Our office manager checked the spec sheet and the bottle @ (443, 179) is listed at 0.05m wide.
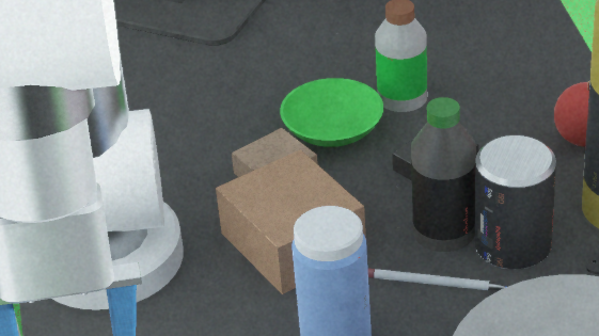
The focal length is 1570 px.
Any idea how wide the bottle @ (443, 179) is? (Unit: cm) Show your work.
Real span ≈ 5.0 cm (as stated)
No estimate is needed, so the answer is 5.0 cm.
